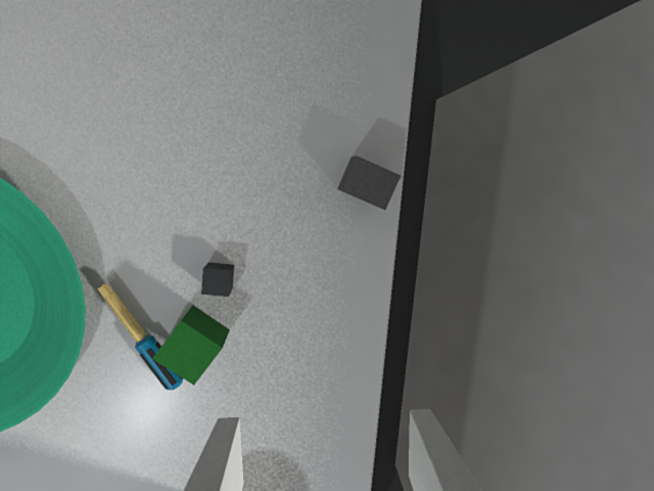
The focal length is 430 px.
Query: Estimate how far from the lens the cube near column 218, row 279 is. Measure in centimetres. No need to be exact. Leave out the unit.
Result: 35
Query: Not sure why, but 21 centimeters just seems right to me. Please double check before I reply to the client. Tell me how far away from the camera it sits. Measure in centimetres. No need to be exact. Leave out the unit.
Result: 35
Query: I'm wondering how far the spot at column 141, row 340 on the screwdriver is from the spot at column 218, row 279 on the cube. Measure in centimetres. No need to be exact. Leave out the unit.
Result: 9
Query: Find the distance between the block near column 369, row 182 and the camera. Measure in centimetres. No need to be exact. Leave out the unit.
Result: 33
